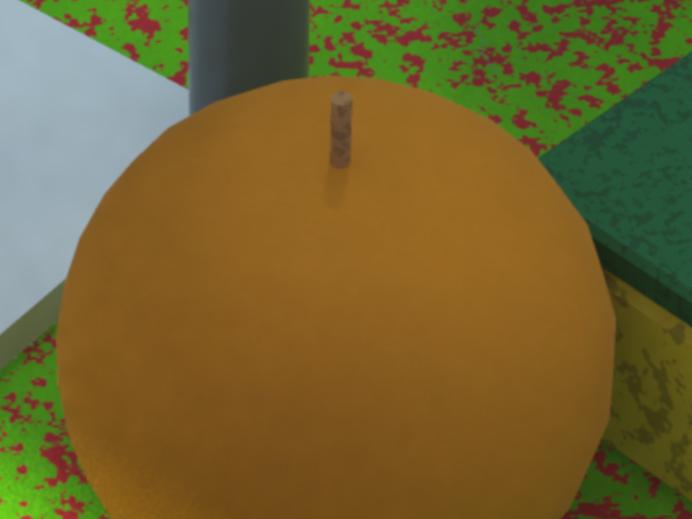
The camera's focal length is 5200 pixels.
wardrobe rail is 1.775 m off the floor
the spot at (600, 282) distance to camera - 0.634 m
